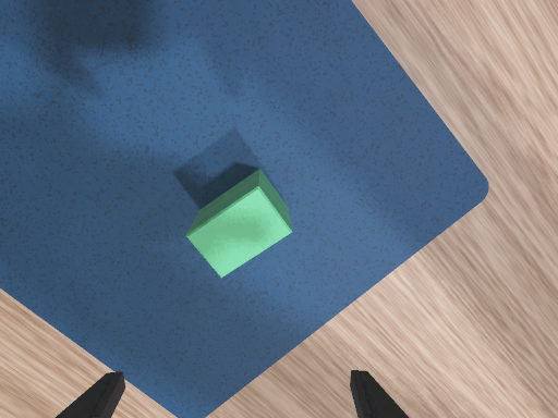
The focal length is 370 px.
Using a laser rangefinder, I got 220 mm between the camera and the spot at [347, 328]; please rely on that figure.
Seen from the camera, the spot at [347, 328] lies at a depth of 220 mm.
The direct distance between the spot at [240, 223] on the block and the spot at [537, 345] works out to 206 mm.
